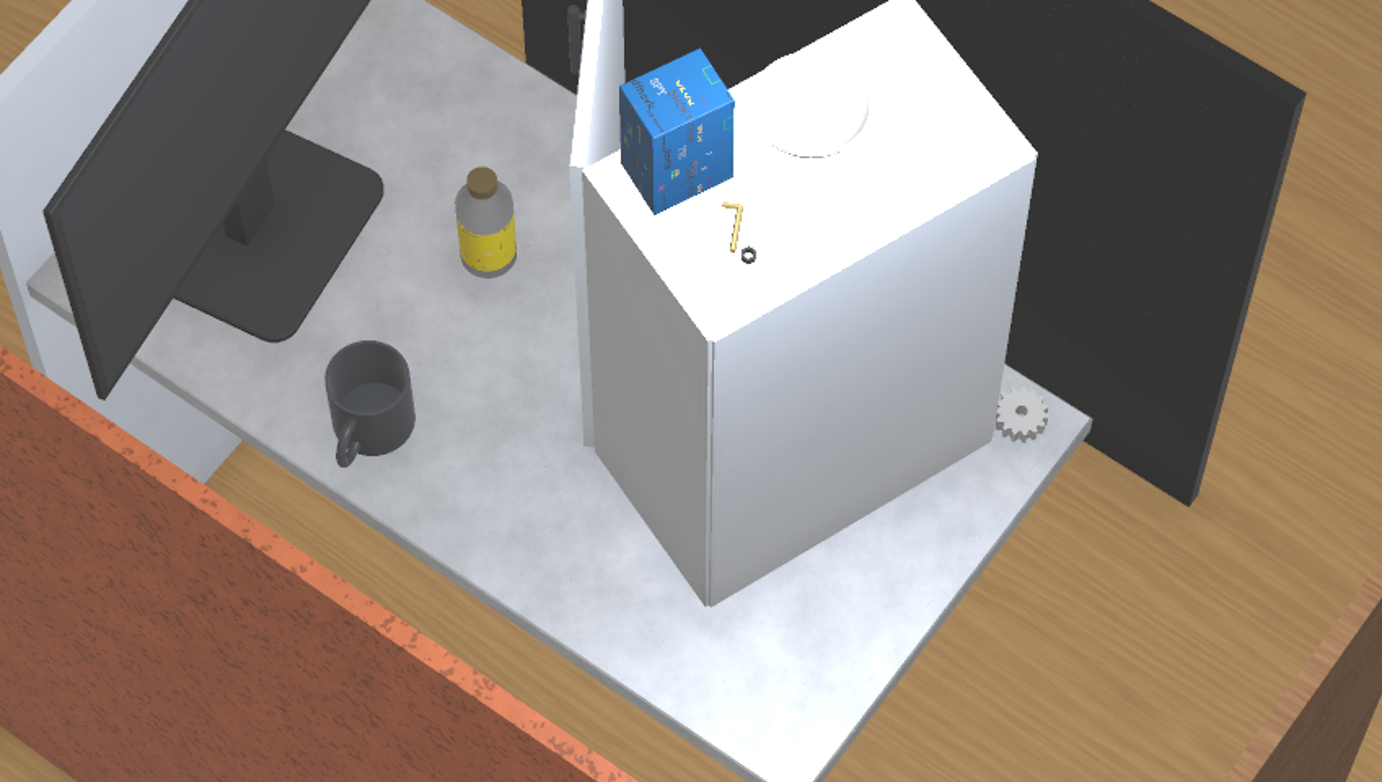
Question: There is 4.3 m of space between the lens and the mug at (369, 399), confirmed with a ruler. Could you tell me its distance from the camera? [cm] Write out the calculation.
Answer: Depth = 430.0 cm (given)
No estimate is needed, so the answer is 430.0 cm.
